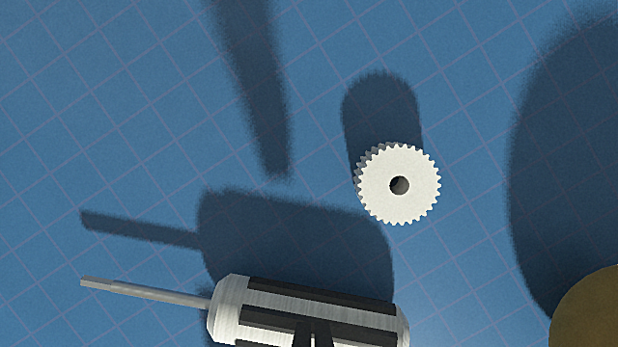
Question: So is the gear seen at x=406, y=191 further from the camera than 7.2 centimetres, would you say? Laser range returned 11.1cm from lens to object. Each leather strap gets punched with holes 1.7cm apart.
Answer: Yes

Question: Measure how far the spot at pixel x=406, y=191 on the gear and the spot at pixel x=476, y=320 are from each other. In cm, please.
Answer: About 5.9 centimetres

